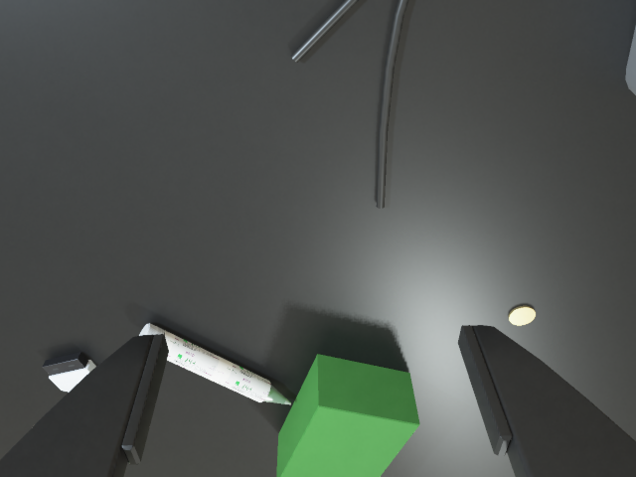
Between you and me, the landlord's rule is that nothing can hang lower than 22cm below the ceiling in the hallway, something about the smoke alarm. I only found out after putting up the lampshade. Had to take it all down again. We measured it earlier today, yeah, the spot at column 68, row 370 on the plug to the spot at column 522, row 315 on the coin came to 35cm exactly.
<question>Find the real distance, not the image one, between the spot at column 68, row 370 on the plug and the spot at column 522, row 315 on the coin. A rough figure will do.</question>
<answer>35cm</answer>
